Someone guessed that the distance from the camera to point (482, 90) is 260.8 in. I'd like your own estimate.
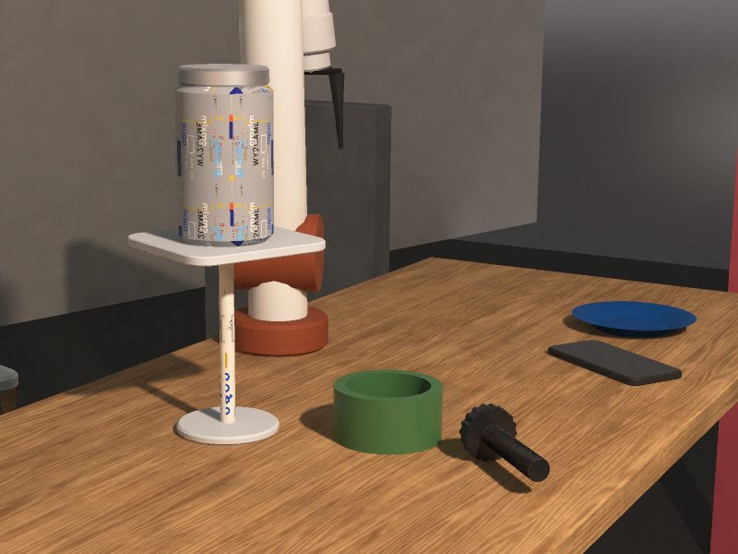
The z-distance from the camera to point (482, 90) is 258.9 in.
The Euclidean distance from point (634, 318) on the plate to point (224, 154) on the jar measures 27.5 in.
